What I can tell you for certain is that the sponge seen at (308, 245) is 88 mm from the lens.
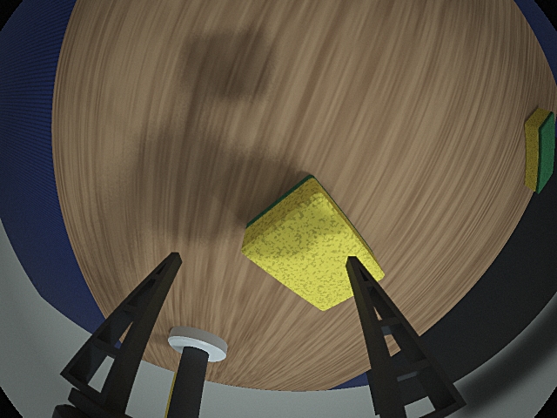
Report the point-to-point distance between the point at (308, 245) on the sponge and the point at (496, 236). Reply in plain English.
213 mm

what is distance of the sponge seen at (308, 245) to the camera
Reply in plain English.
88 mm, as you mentioned.

